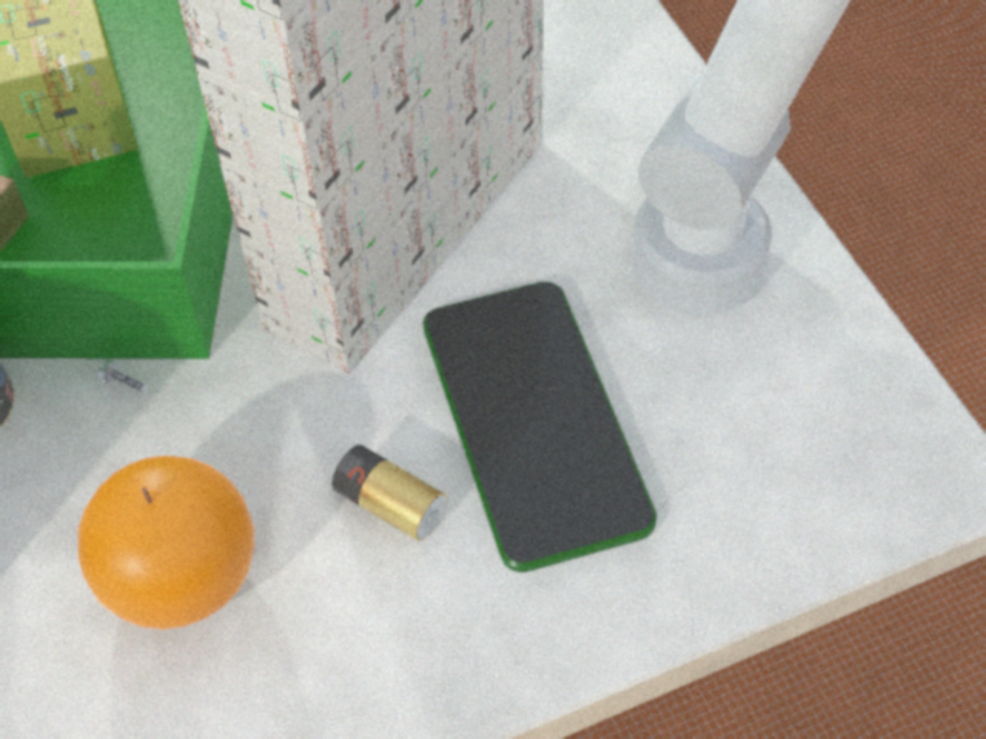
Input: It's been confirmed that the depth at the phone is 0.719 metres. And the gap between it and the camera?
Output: 0.719 metres
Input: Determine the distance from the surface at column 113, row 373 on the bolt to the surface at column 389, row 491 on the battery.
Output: 0.168 metres
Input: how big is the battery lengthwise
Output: 0.055 metres
